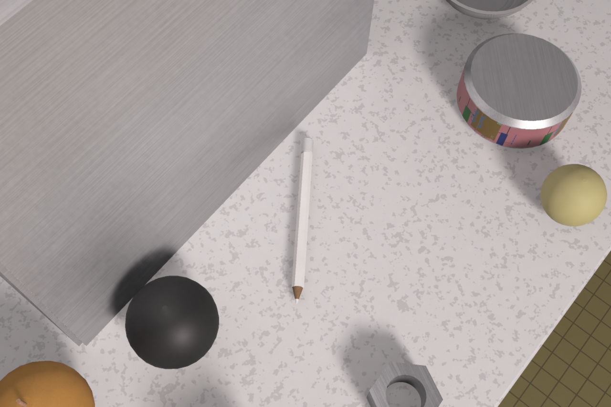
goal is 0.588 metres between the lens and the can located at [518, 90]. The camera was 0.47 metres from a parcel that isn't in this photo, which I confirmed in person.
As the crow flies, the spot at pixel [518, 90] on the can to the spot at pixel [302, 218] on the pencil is 0.179 metres.
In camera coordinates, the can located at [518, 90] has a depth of 0.508 metres.
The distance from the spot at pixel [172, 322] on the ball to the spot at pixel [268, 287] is 0.086 metres.
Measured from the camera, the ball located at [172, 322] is 0.41 metres away.
